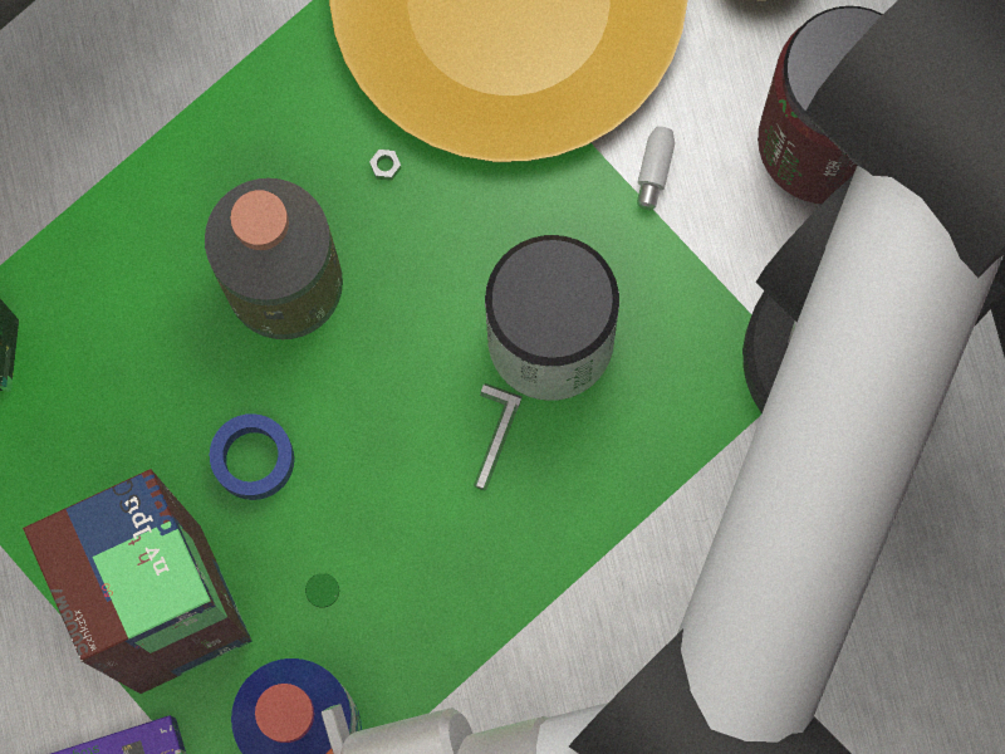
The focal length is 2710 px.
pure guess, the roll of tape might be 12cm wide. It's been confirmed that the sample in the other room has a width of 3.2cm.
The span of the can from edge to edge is 7cm.
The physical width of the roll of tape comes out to 5cm.
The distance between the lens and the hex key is 158cm.
